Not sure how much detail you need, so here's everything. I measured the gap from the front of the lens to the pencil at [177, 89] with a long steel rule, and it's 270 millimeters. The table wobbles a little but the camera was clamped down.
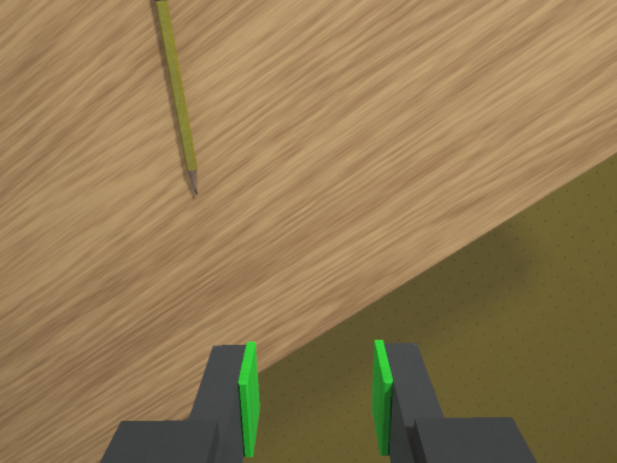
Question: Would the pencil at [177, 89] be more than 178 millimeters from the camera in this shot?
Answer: yes

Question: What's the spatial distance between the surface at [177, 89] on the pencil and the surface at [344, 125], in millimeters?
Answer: approximately 97 millimeters

